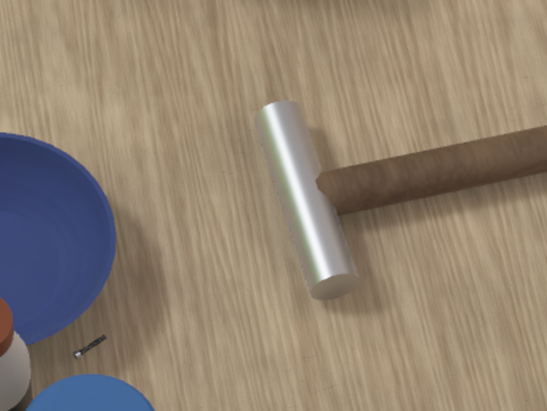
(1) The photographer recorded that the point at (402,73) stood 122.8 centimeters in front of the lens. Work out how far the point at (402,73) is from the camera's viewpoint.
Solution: It's 122.8 centimeters away.
